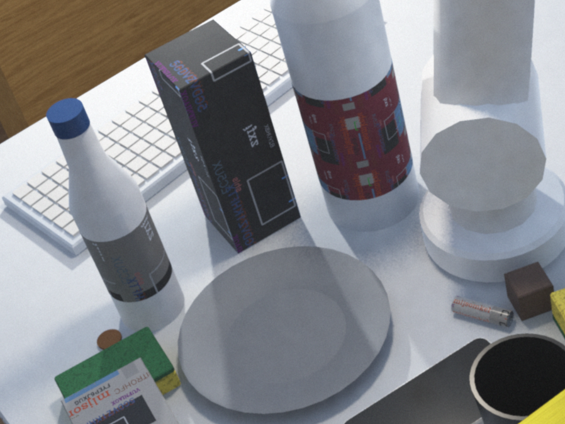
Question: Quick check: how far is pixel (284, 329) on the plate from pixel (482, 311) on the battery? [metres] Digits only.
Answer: 0.17

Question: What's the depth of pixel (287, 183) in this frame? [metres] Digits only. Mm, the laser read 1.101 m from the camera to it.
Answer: 1.101

